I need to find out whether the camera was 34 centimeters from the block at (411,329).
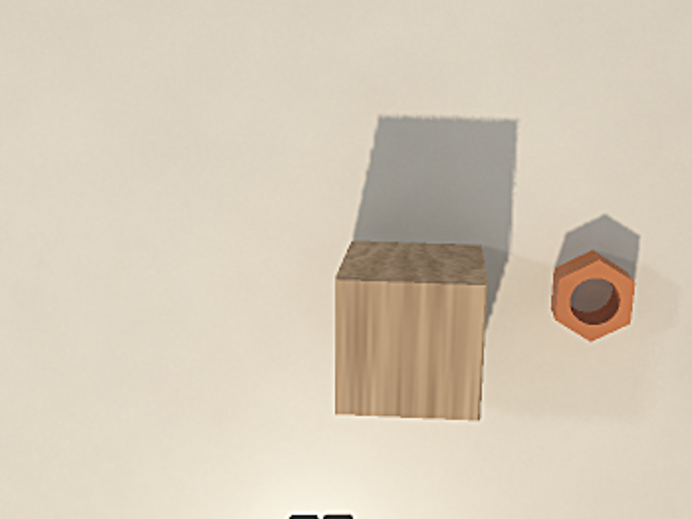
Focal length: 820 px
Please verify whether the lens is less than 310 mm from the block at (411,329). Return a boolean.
true
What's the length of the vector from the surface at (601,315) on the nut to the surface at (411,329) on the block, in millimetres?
77
